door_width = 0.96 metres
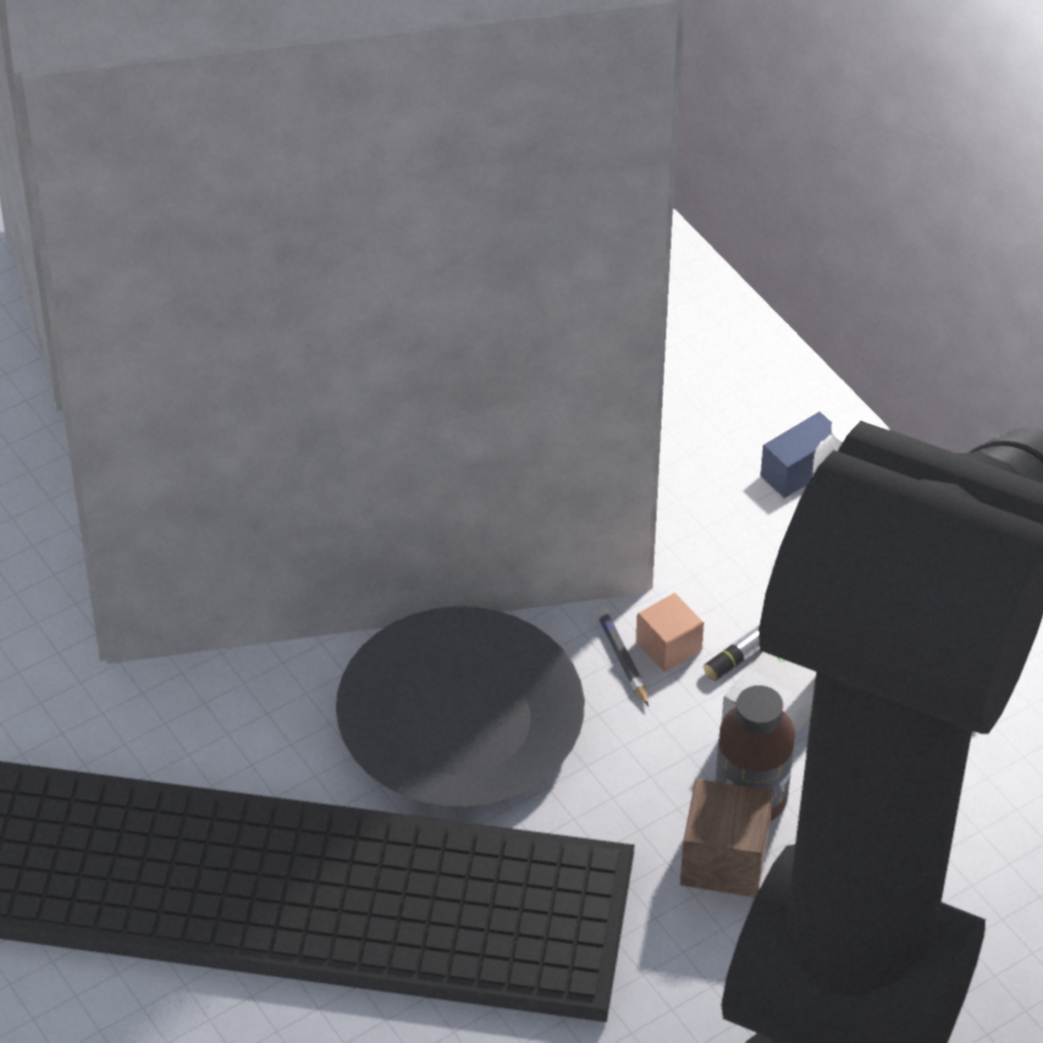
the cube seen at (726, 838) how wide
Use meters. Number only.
0.05

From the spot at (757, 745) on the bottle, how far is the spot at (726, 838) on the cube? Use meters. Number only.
0.06

